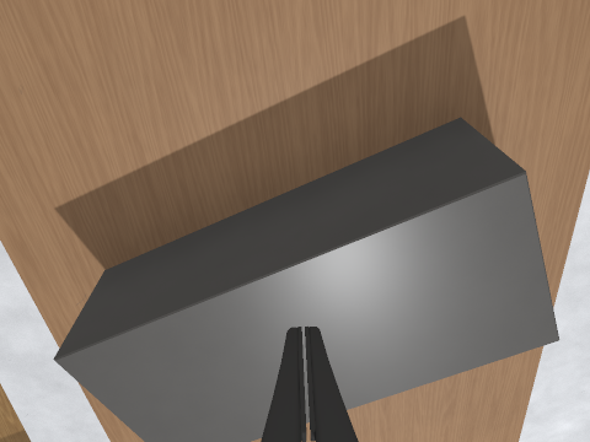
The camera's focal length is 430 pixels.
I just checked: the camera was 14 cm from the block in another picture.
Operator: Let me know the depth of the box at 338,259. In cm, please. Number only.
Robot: 20.6
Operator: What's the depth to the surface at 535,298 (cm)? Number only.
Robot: 22.2
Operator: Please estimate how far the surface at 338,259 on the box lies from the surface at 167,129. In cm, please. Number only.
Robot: 12.8
